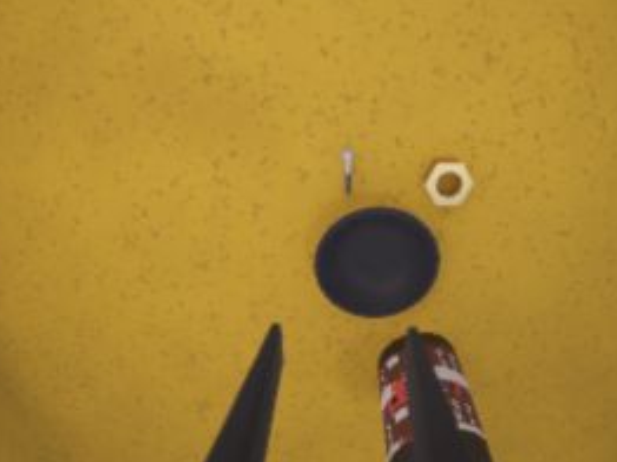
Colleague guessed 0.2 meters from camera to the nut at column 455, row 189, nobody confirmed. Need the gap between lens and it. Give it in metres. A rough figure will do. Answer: 0.27 meters
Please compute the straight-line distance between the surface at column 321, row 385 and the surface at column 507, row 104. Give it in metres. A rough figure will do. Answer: 0.24 meters
